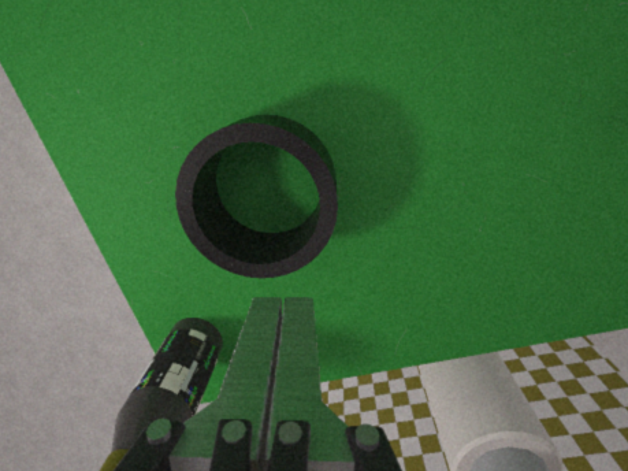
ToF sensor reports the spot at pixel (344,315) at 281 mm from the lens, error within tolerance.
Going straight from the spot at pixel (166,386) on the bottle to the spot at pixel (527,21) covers 300 mm.
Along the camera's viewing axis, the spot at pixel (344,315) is 281 mm out.
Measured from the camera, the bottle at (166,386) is 228 mm away.
